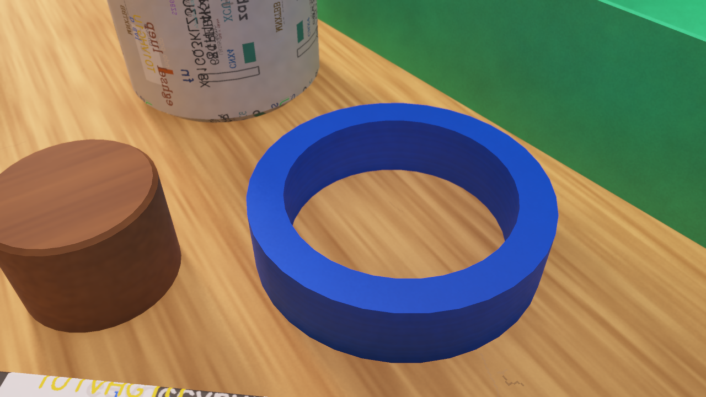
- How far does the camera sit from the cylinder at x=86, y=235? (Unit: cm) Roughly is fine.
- Roughly 16cm.
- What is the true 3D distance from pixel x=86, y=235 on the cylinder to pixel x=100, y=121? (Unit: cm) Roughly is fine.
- Roughly 12cm.
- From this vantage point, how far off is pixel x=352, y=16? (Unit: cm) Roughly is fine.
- Roughly 31cm.
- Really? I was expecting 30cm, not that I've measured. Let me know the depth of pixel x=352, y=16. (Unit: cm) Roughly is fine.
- Roughly 31cm.
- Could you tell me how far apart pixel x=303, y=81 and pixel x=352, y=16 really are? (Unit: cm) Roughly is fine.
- Roughly 6cm.
